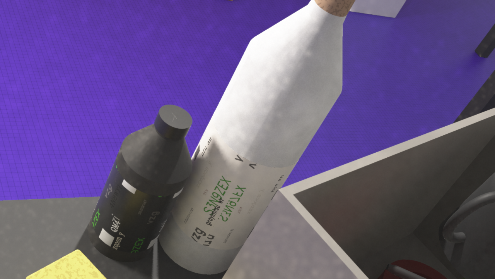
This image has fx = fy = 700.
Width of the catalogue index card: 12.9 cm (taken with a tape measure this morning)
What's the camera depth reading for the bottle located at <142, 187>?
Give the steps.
Real size ≈ 6.4 cm
Edges: (112, 166), (177, 199)
Apparent size = √((177 - 112)² + (199 - 166)²) = 73 px
Distance = focal length × real size / apparent size = 700 × 6.4 / 73 = 61.4 cm
